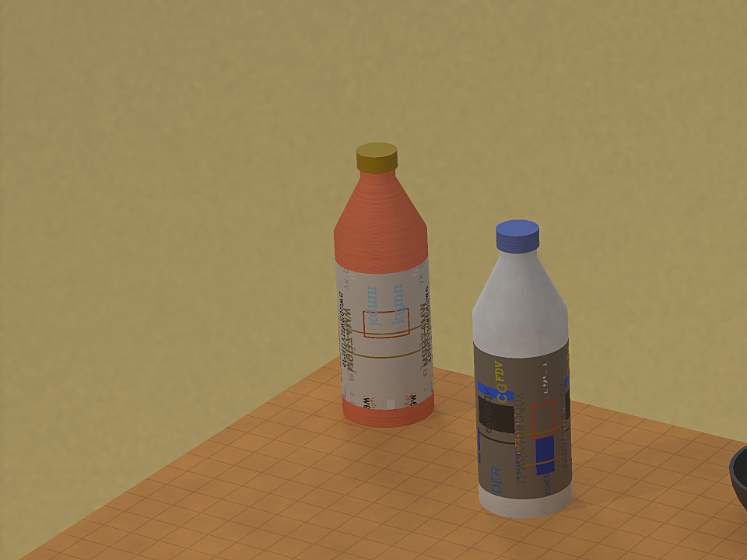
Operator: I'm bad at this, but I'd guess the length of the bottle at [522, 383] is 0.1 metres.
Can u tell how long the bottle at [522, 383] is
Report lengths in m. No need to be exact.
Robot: Roughly 0.2 metres.
